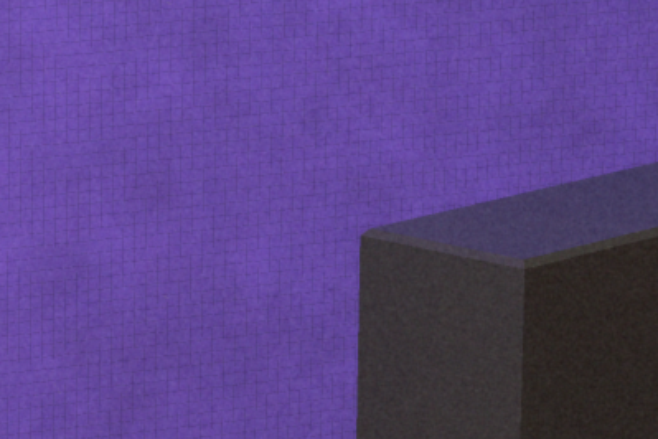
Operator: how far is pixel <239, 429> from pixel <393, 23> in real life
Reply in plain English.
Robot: It's about 0.3 meters.
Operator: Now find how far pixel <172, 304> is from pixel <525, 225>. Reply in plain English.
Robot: It's about 0.72 meters.
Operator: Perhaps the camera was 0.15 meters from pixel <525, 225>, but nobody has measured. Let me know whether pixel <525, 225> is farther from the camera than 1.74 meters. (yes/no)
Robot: Yes
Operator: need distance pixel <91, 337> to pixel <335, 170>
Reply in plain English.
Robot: 0.21 meters or so.
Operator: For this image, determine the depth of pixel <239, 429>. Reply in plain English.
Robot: The depth is 3.63 meters.
